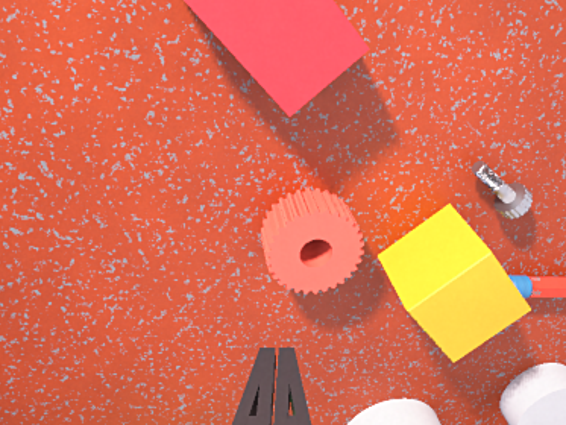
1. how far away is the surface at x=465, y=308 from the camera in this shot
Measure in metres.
0.2 meters
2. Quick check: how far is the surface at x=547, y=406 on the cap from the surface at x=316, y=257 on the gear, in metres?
0.15 meters
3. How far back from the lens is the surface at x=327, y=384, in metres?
0.26 meters
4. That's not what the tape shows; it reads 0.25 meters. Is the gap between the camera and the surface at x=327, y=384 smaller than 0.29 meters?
yep
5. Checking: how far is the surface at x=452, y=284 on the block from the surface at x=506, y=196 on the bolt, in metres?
0.04 meters
